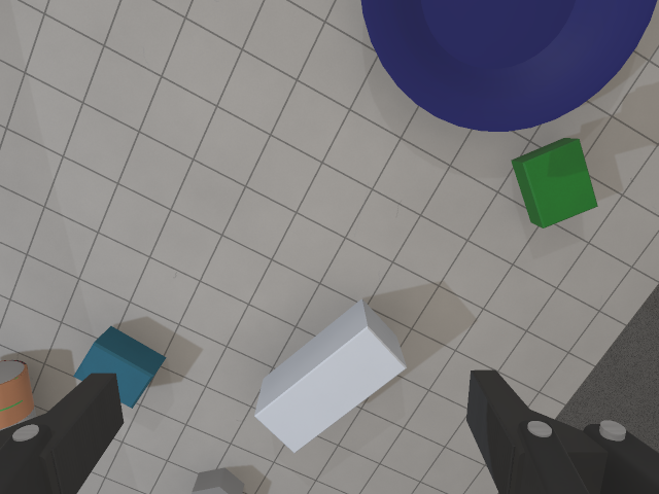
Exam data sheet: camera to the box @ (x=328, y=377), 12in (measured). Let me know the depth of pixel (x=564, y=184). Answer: The camera sees pixel (x=564, y=184) at a depth of 11.8in.
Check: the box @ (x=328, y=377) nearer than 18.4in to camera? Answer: yes
